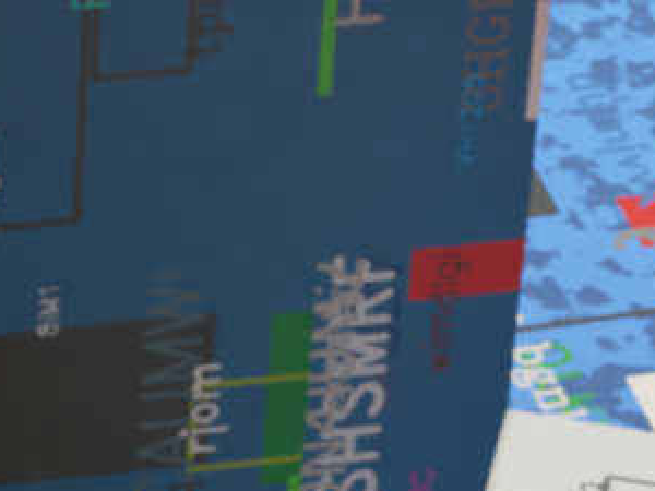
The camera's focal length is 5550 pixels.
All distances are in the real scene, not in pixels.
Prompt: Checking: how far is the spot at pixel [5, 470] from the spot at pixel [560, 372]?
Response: 21.1 cm.

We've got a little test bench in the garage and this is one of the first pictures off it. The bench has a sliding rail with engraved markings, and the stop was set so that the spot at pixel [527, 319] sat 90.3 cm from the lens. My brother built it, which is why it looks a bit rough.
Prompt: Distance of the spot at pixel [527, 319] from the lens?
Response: 90.3 cm.

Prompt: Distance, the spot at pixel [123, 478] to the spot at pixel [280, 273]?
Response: 3.5 cm.

